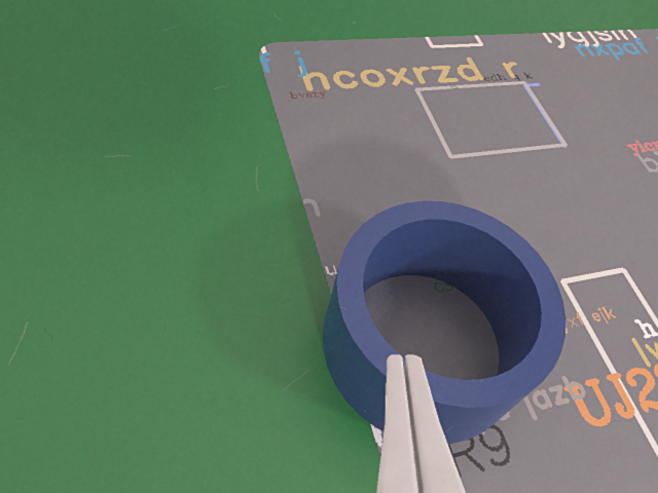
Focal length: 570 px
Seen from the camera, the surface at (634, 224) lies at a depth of 334 millimeters.
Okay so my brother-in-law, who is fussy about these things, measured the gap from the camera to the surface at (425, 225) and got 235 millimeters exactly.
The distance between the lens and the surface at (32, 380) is 219 millimeters.
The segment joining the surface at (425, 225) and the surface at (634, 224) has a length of 149 millimeters.
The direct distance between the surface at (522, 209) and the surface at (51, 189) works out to 236 millimeters.
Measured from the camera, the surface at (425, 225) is 235 millimeters away.
